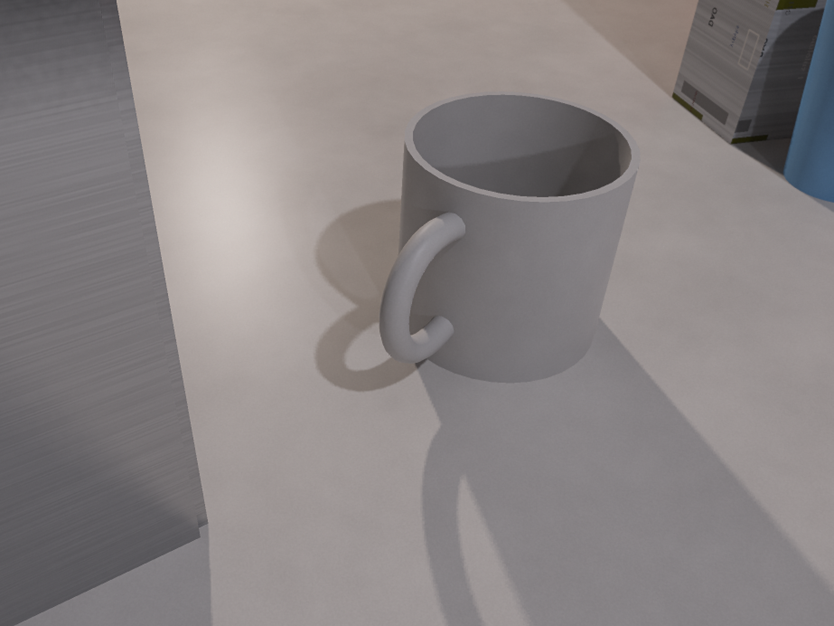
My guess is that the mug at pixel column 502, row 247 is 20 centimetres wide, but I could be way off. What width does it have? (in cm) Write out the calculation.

Distance ≈ 28.9 cm
Endpoints: (400, 215), (613, 258)
Size in pixels = √((613 − 400)² + (258 − 215)²) = 217 px
Focal length ≈ 800 px
Real size = distance × size in pixels / focal length = 28.9 × 217 / 800 = 7.8 cm
